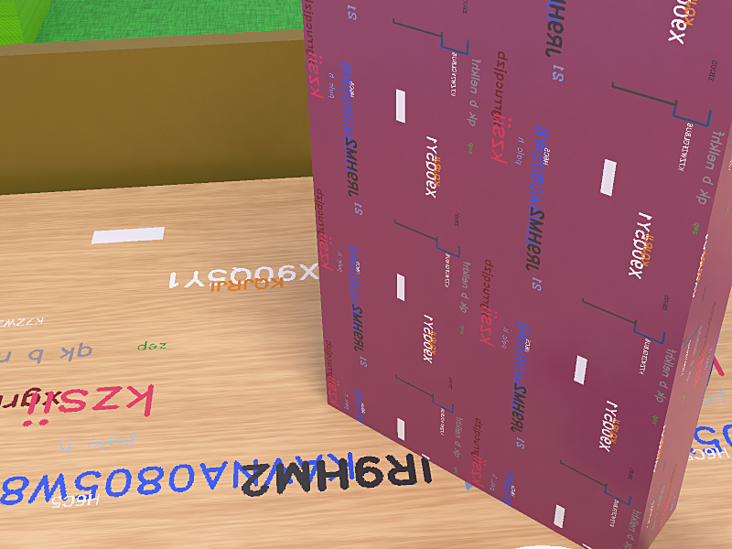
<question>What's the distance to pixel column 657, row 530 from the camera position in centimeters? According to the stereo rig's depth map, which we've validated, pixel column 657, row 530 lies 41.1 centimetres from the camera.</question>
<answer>41.1 centimetres</answer>
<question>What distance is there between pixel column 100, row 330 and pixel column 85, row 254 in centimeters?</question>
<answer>7.4 centimetres</answer>
